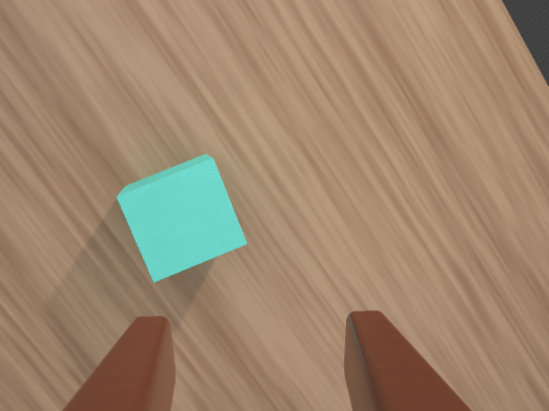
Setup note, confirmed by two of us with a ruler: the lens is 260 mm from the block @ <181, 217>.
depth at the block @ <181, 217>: 260 mm
